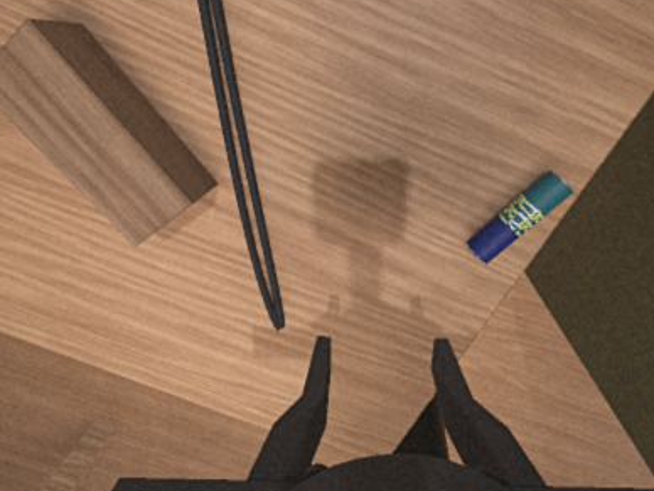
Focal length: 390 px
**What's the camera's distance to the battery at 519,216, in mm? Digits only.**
170

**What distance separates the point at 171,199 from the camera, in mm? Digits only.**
171

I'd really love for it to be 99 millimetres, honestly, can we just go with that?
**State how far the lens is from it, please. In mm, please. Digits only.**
171

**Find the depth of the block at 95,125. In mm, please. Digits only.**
160

